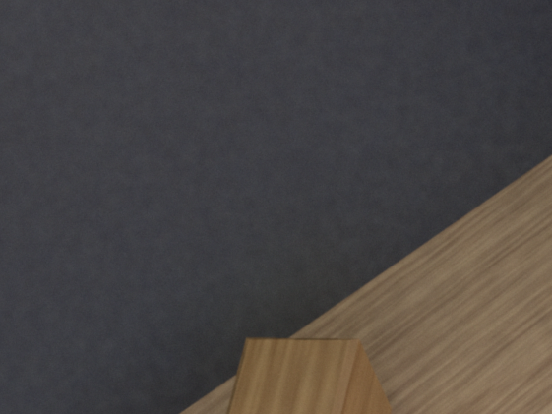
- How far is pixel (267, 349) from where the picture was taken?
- 0.494 m.
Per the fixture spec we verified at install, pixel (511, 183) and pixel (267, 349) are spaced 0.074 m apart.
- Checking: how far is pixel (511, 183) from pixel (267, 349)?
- 0.074 m.
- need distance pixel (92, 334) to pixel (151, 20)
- 0.071 m.
